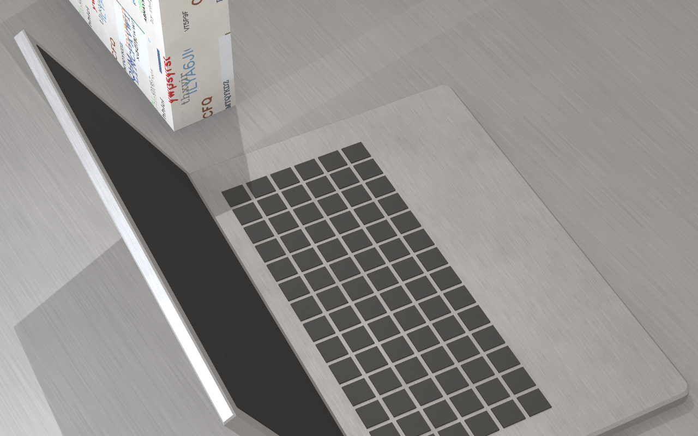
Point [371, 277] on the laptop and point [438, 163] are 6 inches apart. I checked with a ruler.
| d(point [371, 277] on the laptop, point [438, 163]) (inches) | 6 |
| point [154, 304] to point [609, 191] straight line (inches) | 17 |
